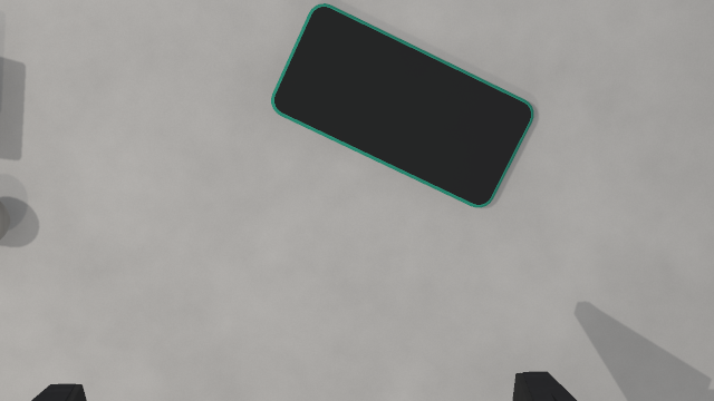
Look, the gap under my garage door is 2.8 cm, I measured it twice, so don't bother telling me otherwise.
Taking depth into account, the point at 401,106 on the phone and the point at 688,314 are 22 cm apart.
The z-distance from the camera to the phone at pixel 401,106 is 35.5 cm.
